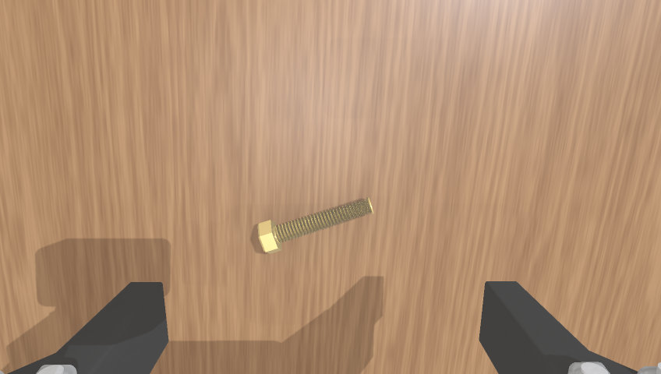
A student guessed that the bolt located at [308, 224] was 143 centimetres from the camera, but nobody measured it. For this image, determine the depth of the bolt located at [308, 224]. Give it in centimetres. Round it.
18
